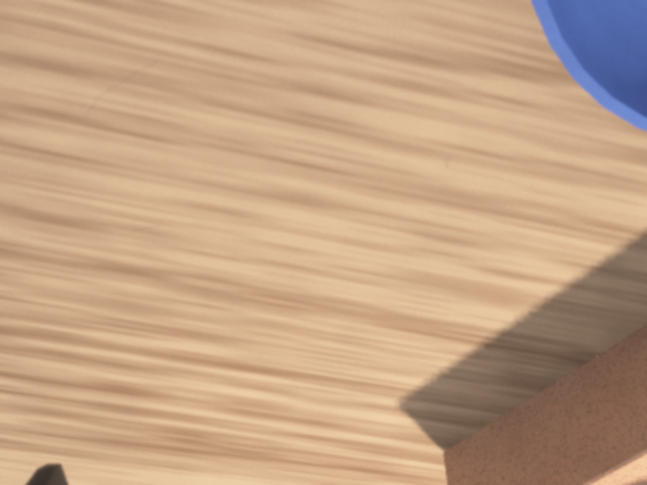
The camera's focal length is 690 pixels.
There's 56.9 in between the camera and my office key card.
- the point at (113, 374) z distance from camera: 9.7 in.
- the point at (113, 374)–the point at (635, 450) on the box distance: 6.8 in.
